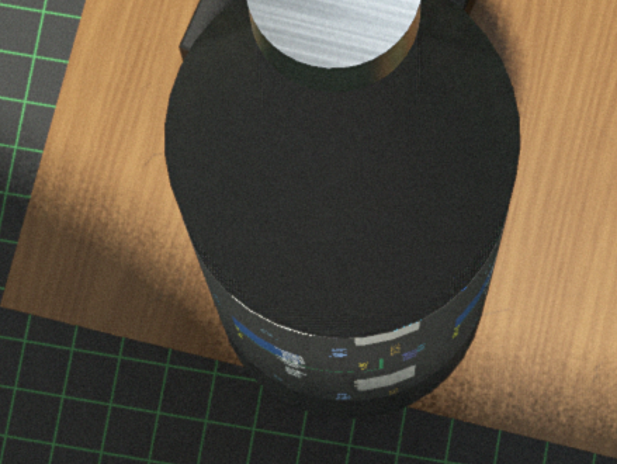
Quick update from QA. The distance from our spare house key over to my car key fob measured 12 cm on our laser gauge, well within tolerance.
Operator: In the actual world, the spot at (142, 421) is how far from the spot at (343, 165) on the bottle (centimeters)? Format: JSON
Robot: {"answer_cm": 24.3}
